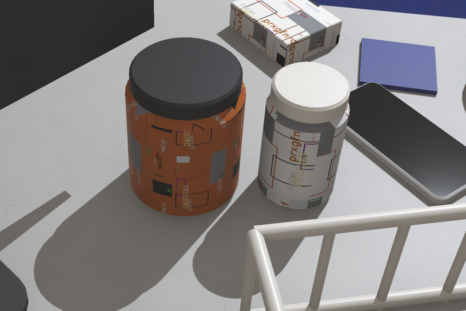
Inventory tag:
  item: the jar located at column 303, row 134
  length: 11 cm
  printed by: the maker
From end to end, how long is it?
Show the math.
Real span ≈ 11.0 cm (from the question)
So the length is 11.0 cm.
